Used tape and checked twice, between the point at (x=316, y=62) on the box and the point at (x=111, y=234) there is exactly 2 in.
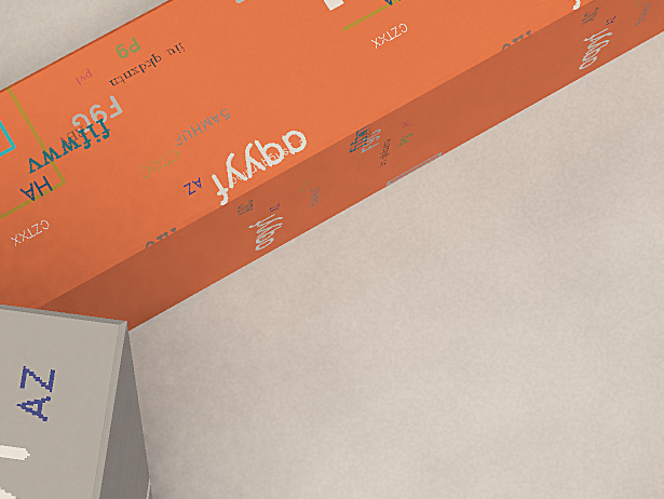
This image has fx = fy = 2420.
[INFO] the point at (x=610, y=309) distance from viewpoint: 19.4 in
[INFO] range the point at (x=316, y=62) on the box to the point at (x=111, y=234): 2 in
